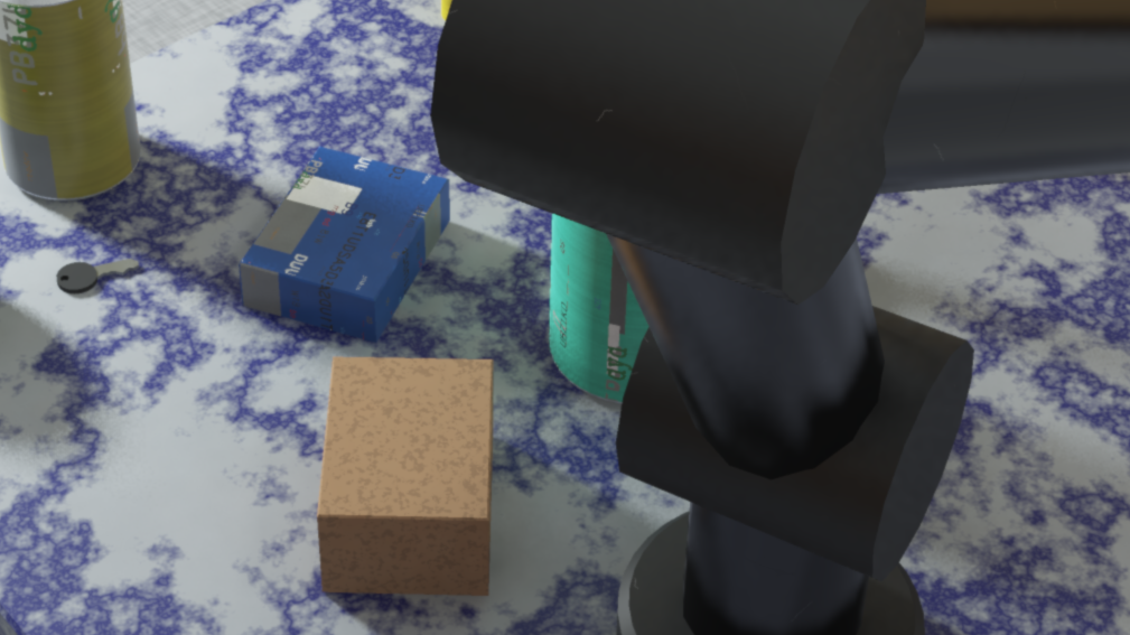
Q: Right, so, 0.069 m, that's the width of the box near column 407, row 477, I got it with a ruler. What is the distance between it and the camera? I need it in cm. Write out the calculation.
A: True size = 6.9 cm (from the question)
Endpoints: (321, 473), (490, 477)
Size in the image = √((490 - 321)² + (477 - 473)²) = 169 px
Focal length ≈ 2370 px
Distance = focal length · true size / size in the image = 2370 · 6.9 / 169 = 96.8 cm
